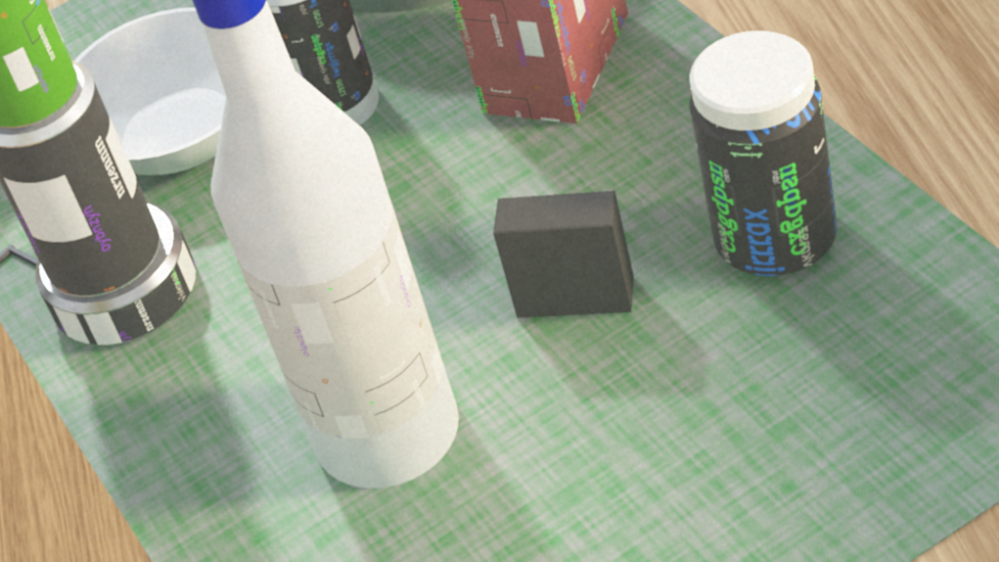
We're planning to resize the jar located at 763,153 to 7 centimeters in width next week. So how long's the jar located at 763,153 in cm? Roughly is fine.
Roughly 13 centimeters.
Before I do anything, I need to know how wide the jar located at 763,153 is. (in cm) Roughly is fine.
Roughly 6 centimeters.
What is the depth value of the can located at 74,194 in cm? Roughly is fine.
Roughly 108 centimeters.
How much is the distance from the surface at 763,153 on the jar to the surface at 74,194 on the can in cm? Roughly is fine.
Roughly 35 centimeters.
